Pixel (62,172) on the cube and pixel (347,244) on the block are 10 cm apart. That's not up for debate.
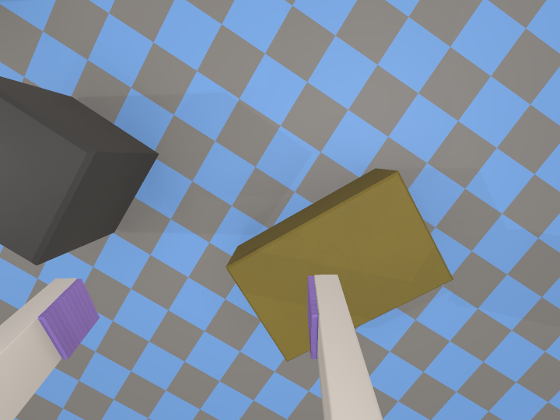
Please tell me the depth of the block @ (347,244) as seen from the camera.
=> Depth: 10.7 cm.
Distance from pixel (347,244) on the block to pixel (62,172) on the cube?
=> The answer is 10 cm.
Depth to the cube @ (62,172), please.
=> The depth is 8.7 cm.
